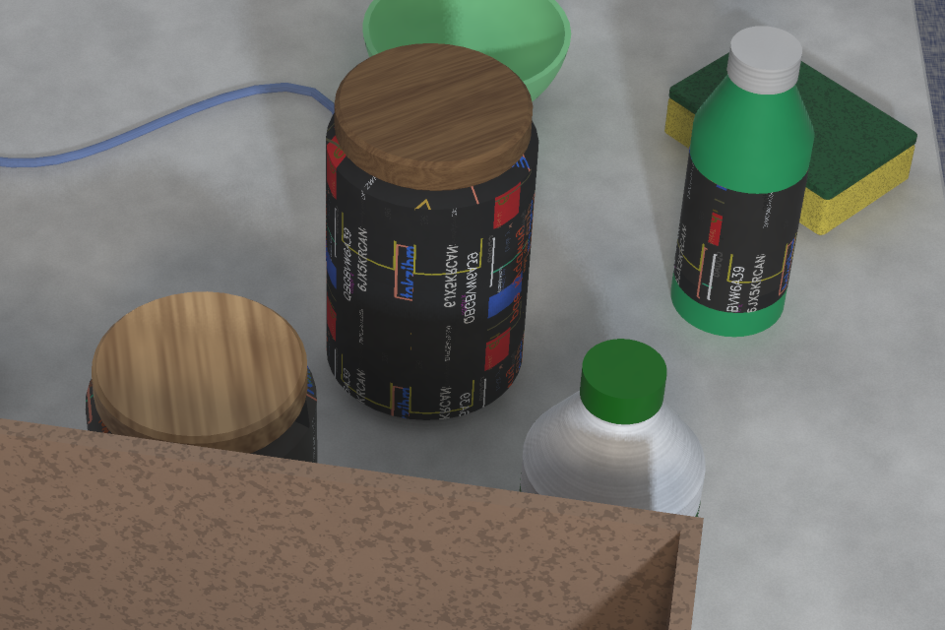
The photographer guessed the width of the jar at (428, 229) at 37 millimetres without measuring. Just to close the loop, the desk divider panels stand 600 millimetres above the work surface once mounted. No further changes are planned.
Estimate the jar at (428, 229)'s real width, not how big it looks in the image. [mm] 85
